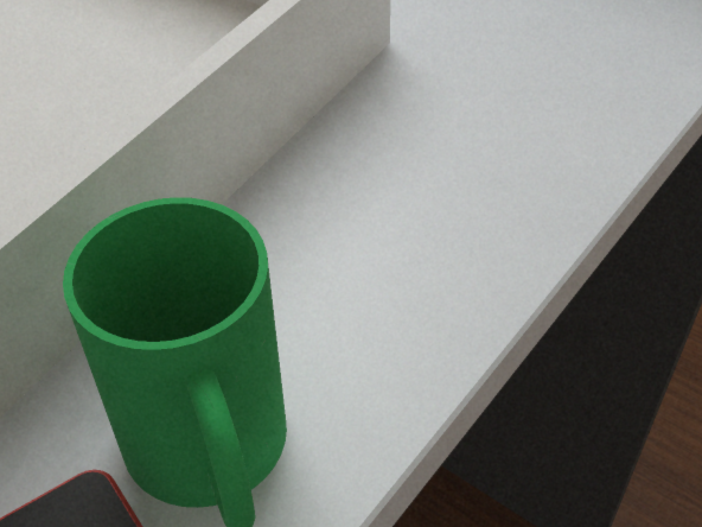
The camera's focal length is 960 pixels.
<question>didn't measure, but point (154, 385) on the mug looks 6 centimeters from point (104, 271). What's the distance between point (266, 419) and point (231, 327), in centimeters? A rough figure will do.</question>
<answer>6</answer>
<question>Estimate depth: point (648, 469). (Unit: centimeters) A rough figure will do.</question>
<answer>131</answer>
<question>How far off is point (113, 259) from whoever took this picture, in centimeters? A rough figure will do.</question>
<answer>34</answer>
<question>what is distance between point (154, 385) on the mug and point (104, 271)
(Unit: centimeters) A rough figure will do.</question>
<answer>5</answer>
